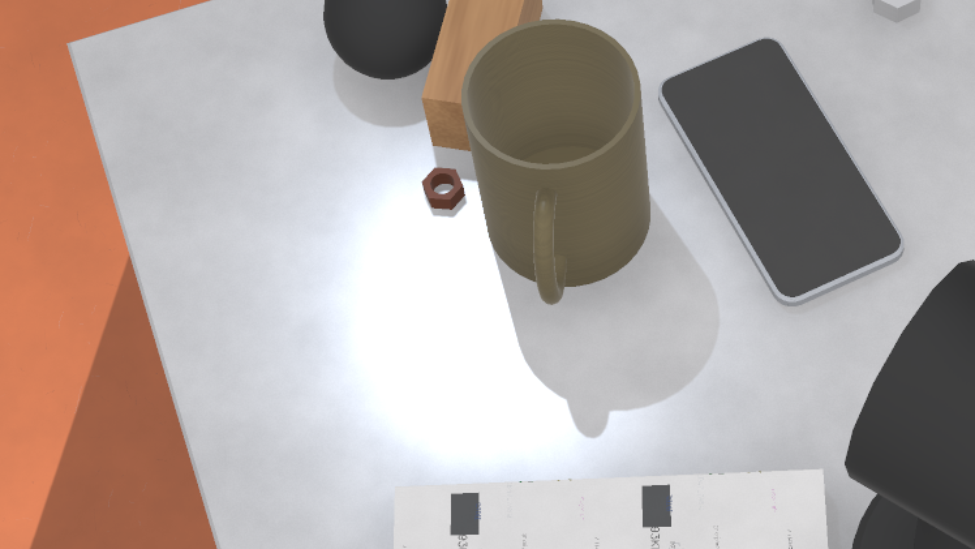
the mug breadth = 0.08 m
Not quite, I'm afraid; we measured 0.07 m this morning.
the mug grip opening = 0.07 m
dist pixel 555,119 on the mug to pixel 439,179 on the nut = 0.06 m
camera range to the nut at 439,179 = 1.02 m
